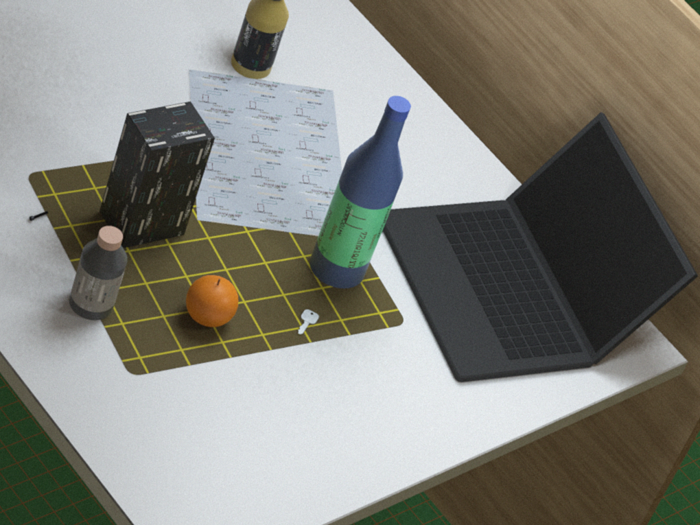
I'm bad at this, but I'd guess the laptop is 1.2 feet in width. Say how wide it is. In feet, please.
1.1 feet
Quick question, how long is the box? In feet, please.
0.7 feet
